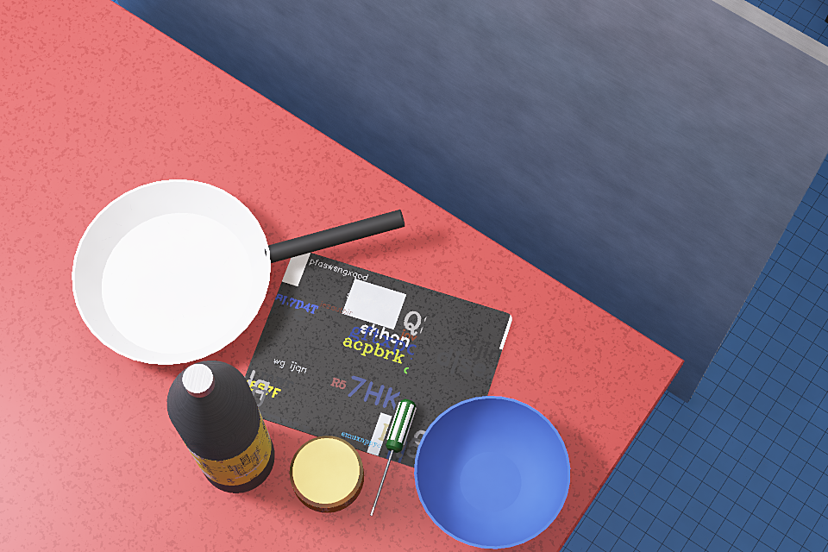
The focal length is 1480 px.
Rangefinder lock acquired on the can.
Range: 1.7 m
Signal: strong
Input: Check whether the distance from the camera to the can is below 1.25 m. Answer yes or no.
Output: No
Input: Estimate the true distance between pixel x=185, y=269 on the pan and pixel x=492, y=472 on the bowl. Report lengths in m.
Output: 0.45
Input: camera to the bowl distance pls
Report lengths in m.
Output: 1.73
